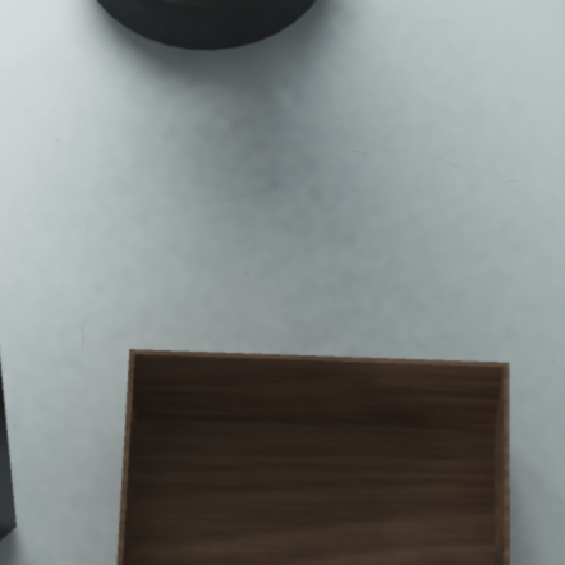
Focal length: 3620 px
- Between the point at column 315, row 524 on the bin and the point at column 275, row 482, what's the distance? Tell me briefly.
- Looks like 0.03 m.
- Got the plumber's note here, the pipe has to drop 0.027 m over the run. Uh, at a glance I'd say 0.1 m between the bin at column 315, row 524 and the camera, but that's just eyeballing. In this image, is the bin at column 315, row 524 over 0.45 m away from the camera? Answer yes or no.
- yes
